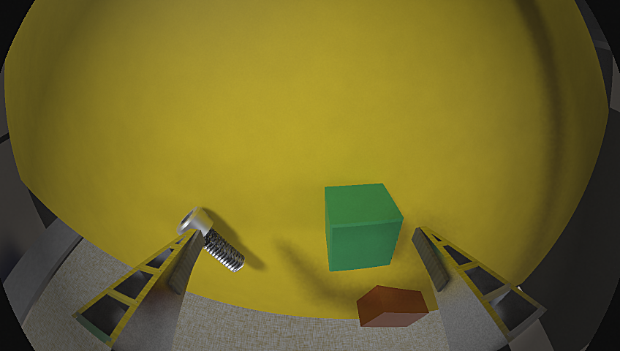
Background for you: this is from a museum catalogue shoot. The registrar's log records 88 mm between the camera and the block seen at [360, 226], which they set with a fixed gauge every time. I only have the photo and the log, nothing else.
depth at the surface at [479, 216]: 137 mm
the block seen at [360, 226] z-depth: 88 mm
